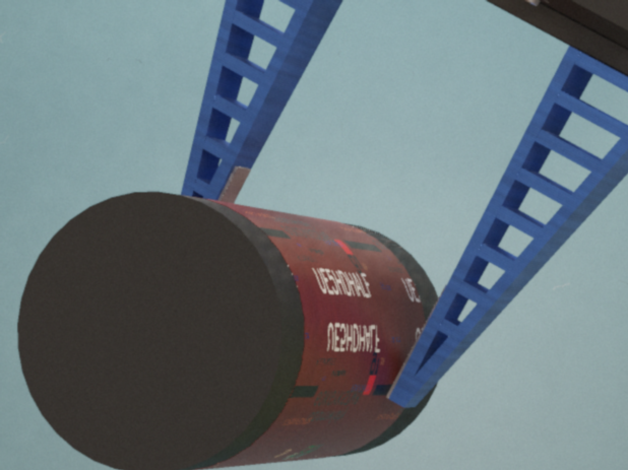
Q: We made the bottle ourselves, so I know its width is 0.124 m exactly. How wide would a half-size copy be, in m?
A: It works out to 0.062 m.
